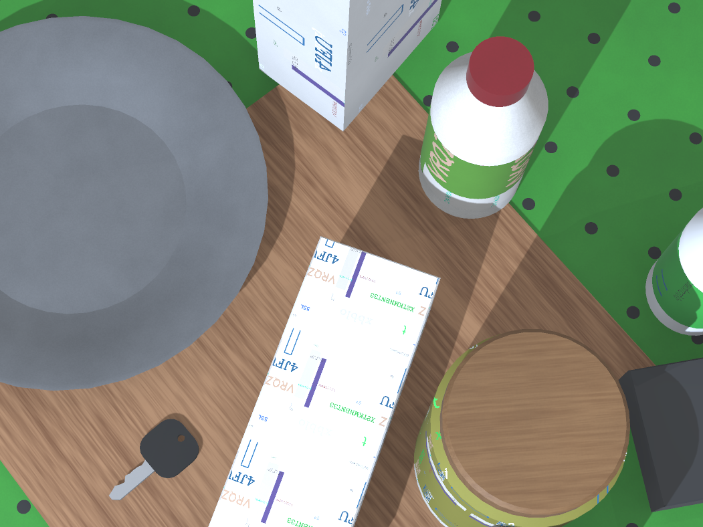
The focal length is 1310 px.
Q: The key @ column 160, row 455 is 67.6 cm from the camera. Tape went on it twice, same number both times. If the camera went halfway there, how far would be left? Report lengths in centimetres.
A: 33.8 cm
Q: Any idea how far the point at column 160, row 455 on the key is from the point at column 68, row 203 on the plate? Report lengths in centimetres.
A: about 15 cm
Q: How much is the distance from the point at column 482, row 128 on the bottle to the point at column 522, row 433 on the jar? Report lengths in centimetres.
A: about 15.2 cm
